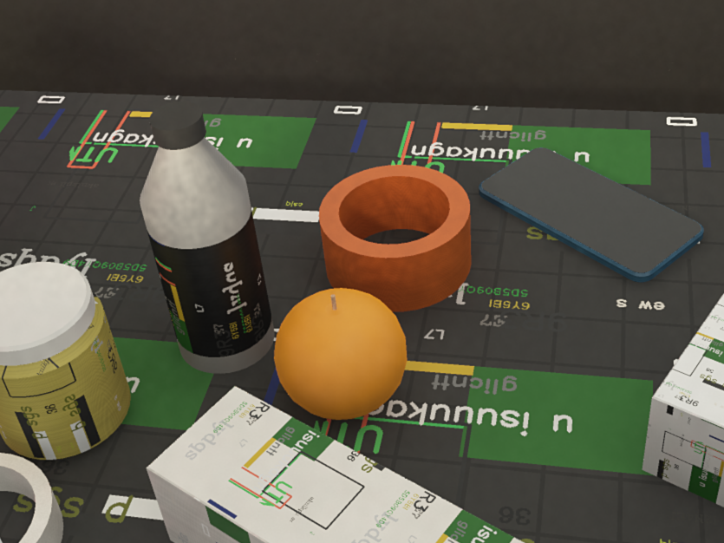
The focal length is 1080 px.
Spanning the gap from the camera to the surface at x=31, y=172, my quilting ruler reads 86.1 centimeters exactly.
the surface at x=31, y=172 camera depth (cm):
86.1
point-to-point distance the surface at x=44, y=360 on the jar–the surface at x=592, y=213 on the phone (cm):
38.2
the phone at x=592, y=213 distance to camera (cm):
75
